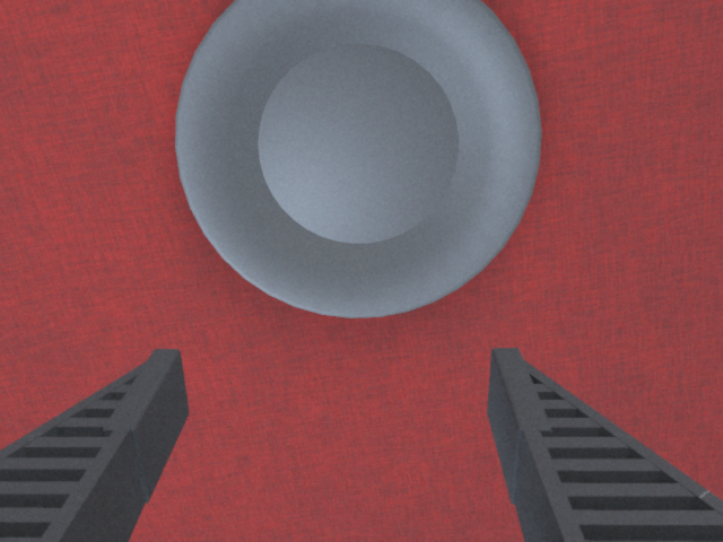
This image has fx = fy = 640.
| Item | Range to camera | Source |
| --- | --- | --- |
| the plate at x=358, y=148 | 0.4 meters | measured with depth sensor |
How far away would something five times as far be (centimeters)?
200 centimetres
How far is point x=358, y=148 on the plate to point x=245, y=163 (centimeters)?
7.2 centimetres
